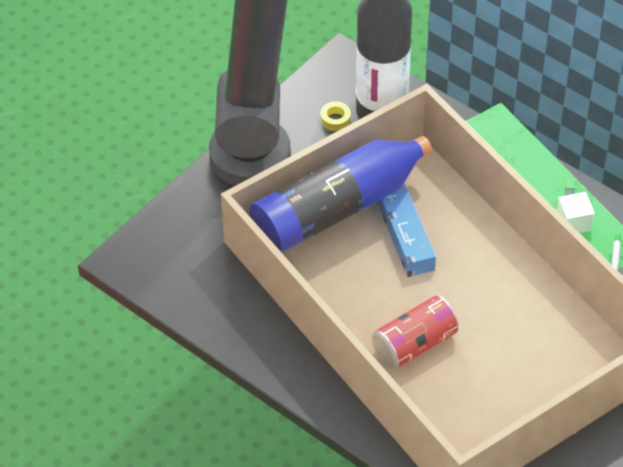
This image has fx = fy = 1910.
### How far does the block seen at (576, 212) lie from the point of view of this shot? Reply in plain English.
About 9.9ft from the camera.

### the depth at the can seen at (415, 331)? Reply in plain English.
It's about 9.4ft away.

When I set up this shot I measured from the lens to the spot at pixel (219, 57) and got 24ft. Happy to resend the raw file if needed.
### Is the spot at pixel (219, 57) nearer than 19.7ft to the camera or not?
no

